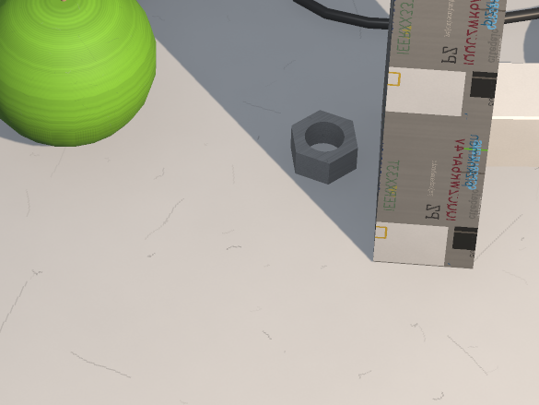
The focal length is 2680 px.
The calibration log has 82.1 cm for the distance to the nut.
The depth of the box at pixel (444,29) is 71.7 cm.
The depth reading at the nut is 82.1 cm.
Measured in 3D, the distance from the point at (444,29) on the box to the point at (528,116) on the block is 9.4 cm.
